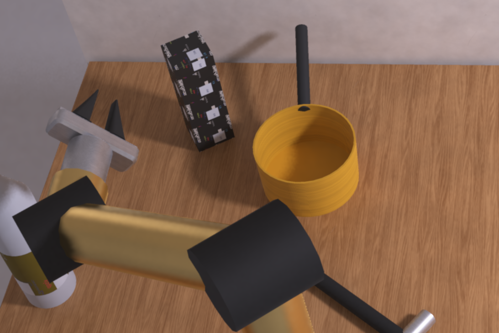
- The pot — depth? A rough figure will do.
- 184 cm
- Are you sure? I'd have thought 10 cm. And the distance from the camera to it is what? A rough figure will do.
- 184 cm
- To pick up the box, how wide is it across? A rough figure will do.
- 8 cm
